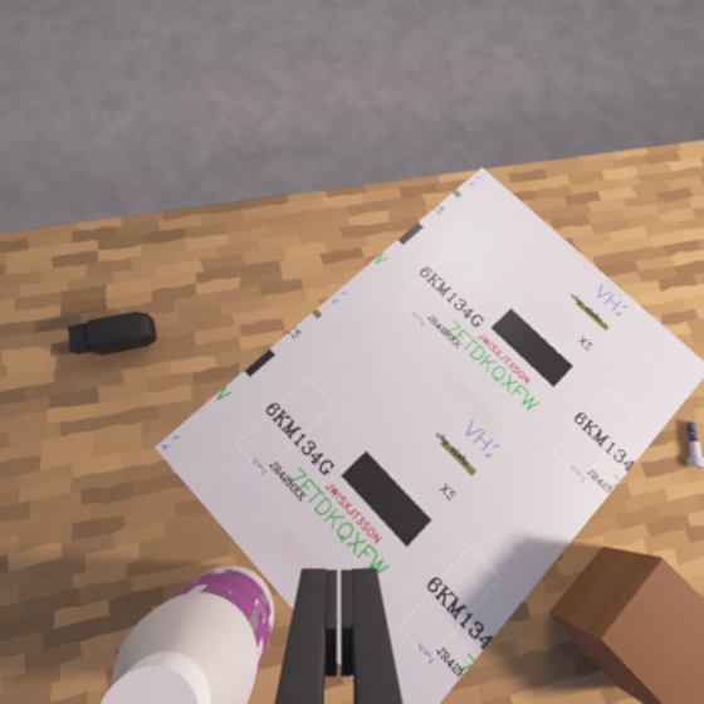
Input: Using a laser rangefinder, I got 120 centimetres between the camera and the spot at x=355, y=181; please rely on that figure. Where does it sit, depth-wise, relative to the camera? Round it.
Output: 120 centimetres
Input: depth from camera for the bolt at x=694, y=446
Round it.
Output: around 29 centimetres
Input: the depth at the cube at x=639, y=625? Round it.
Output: around 22 centimetres
